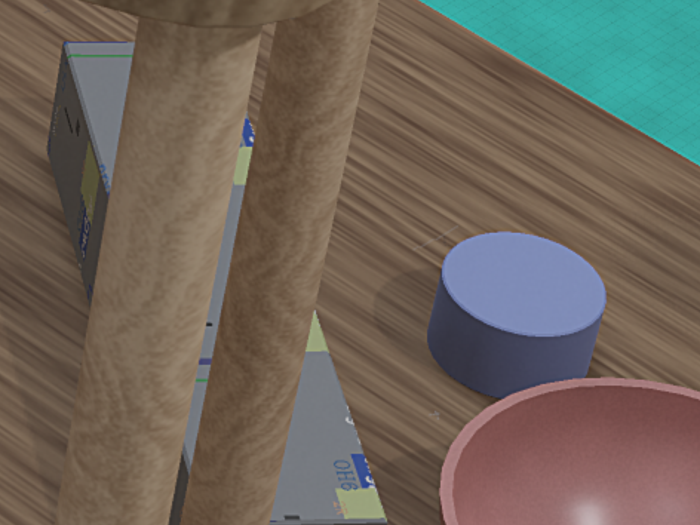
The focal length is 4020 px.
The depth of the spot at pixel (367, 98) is 114 cm.
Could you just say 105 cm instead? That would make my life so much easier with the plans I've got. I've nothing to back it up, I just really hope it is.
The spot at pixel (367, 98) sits 114 cm from the camera.
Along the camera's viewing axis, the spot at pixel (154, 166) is 62 cm out.
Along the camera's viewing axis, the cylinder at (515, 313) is 103 cm out.
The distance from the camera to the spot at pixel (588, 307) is 104 cm.
